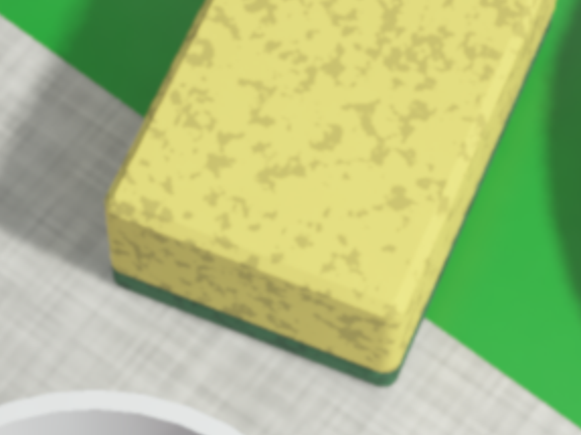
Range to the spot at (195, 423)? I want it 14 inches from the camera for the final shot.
roughly 15.1 inches
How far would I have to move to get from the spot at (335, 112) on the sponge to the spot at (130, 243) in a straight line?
roughly 1.7 inches
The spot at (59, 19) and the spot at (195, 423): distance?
roughly 6.1 inches
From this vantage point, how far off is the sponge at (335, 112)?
roughly 18.4 inches
